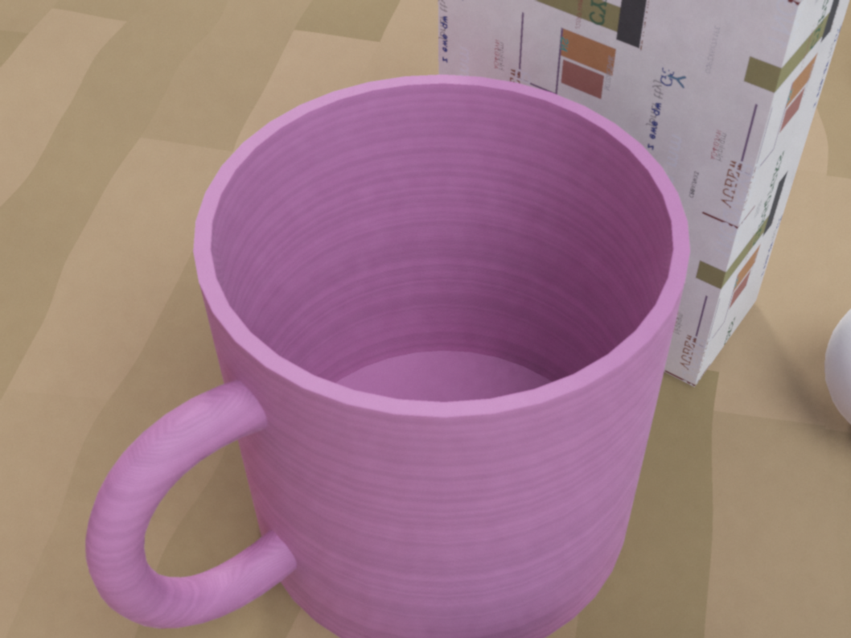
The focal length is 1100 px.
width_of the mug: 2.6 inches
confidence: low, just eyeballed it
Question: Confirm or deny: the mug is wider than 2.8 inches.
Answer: Yes

